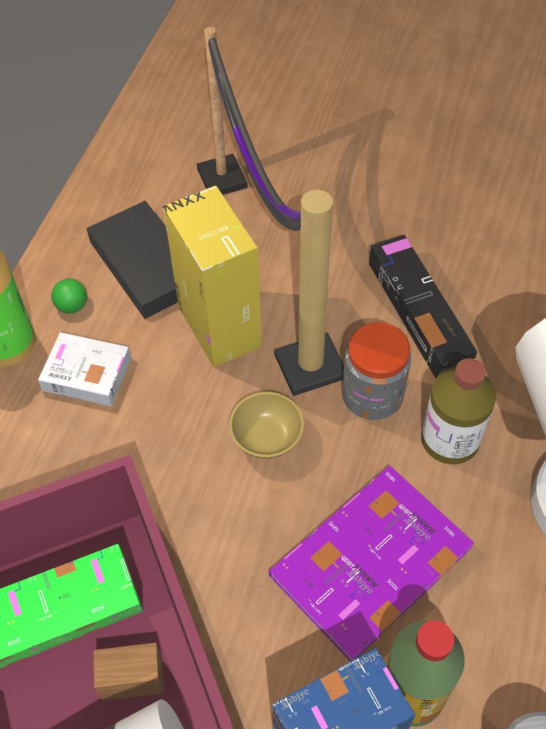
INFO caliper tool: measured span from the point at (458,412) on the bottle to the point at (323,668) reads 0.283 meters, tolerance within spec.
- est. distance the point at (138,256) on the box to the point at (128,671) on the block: 0.508 meters
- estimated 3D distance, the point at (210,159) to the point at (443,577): 0.631 meters
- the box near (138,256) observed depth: 1.169 meters
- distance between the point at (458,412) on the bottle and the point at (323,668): 0.283 meters
